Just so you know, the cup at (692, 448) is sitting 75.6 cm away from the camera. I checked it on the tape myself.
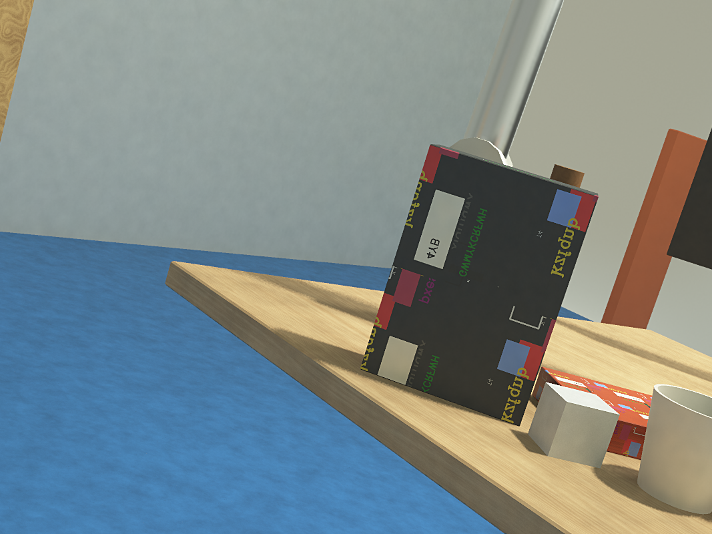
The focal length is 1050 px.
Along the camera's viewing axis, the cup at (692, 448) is 75.6 cm out.
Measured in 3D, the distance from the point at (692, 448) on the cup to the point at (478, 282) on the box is 20.8 cm.
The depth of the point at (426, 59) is 520.2 cm.
